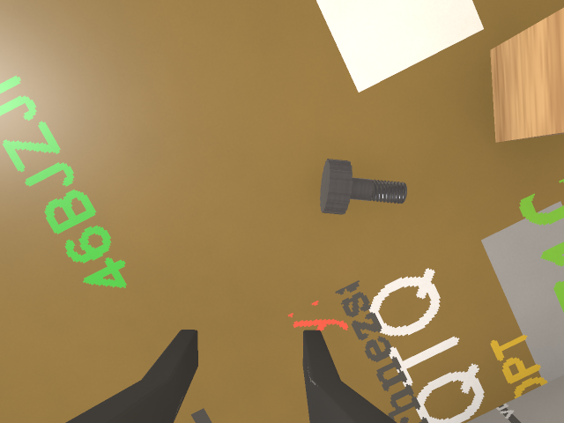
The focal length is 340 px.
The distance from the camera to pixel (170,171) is 0.13 metres.
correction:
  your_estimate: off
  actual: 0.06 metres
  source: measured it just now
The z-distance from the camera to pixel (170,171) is 0.06 metres.
